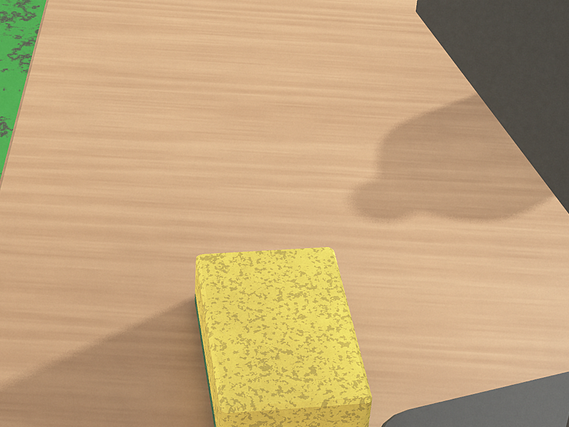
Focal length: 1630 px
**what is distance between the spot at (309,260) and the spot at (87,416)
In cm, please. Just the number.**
13.6

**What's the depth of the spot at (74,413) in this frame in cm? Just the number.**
77.1

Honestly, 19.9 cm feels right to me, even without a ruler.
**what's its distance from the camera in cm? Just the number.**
77.1

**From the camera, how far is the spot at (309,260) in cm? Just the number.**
81.7

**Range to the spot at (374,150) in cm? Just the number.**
94.1

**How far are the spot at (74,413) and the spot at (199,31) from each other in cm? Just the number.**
33.2

